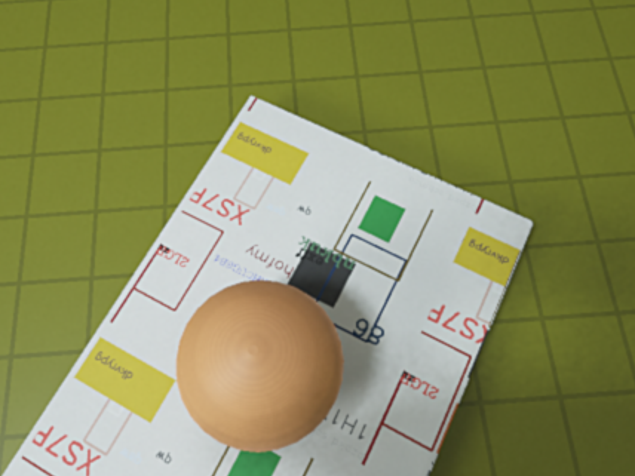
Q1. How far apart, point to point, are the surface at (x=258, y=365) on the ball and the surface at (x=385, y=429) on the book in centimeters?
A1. 7.3 centimetres.

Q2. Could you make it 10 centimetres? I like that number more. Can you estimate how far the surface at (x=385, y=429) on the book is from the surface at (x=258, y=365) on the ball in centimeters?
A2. 7.3 centimetres.

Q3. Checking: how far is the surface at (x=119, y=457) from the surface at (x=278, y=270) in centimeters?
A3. 9.3 centimetres.

